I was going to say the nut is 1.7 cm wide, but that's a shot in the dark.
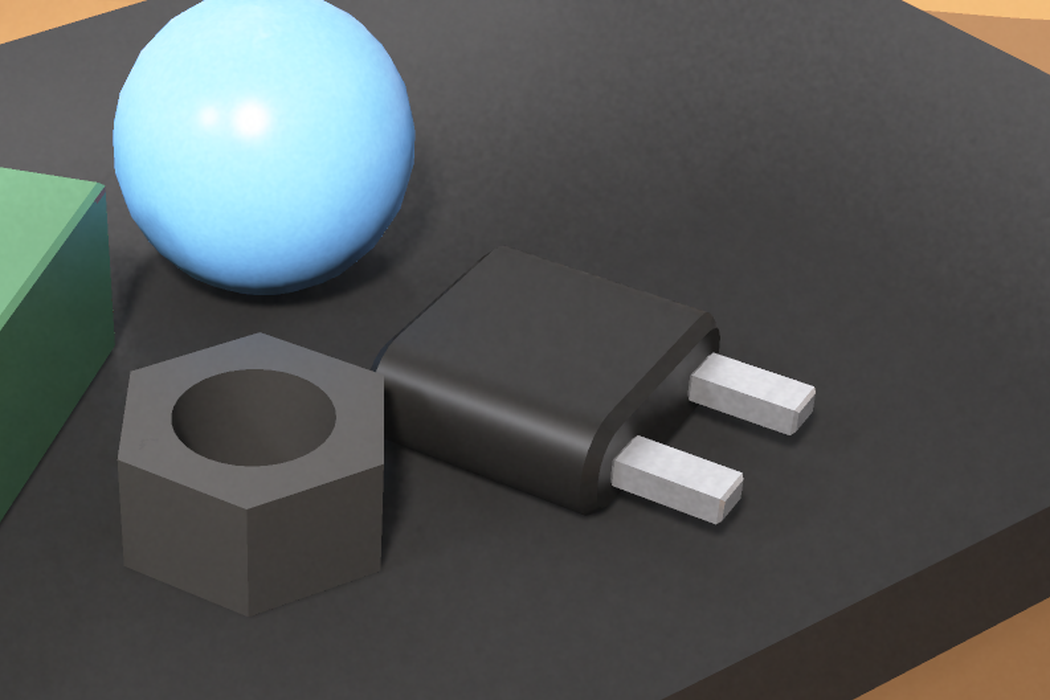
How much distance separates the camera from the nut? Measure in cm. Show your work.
True span: about 3.2 cm
Edges: (118, 474), (383, 474)
Span in the image = 383 - 118 = 265 px
Focal length: about 2290 px
Distance = focal length * true span / span in the image = 2290 * 3.2 / 265 = 27.7 cm
